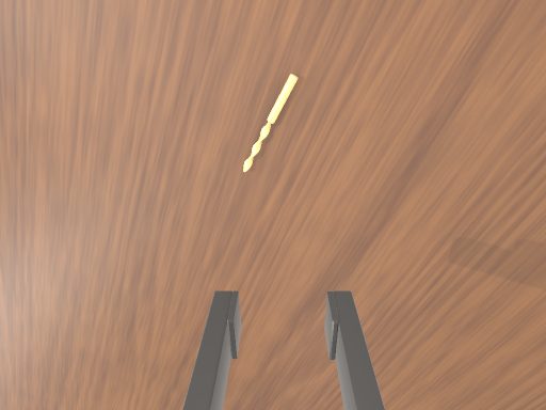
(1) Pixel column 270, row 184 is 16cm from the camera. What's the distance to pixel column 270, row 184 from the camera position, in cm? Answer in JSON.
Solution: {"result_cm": 16}
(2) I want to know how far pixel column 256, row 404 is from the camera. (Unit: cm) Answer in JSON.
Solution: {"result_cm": 24.2}
